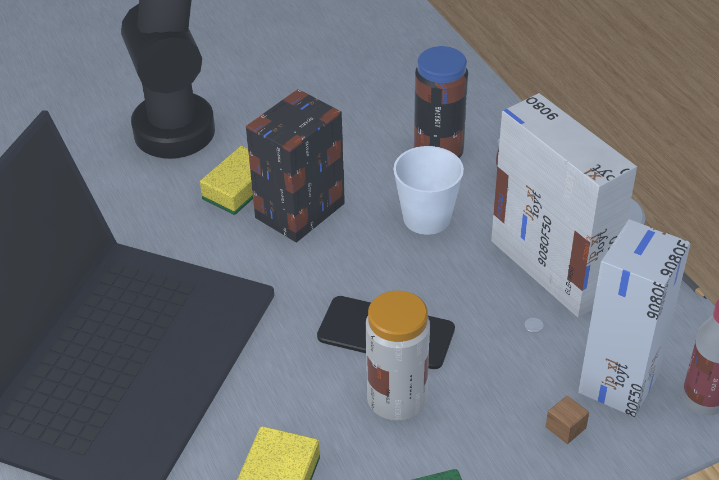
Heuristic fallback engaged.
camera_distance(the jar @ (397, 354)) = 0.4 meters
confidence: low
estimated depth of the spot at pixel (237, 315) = 1.4 meters
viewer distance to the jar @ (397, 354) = 1.3 meters
